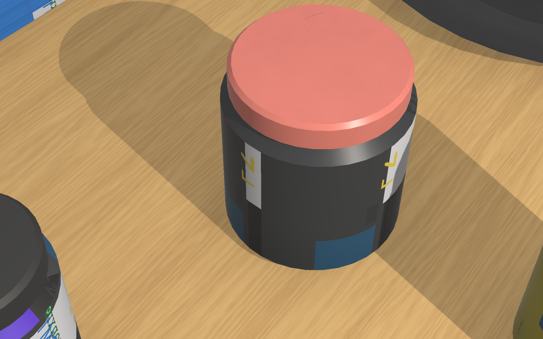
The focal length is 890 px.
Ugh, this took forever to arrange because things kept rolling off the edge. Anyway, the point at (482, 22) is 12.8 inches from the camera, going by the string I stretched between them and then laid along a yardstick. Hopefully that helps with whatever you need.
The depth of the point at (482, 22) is 12.8 inches.
